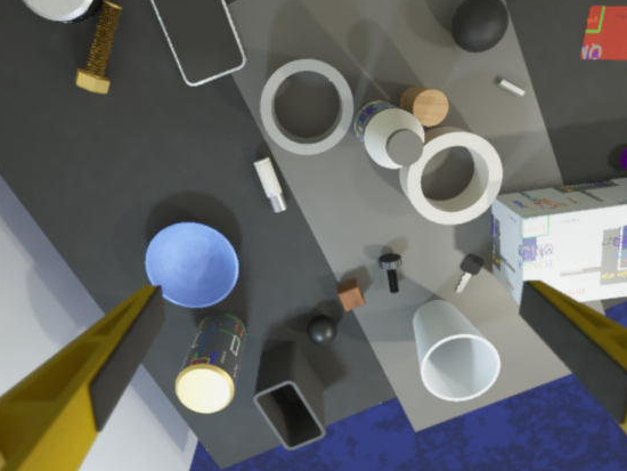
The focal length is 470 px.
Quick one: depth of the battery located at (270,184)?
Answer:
About 0.547 m
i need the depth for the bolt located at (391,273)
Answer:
About 0.586 m
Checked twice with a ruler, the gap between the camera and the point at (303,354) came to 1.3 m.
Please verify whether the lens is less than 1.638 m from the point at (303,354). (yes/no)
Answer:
Yes
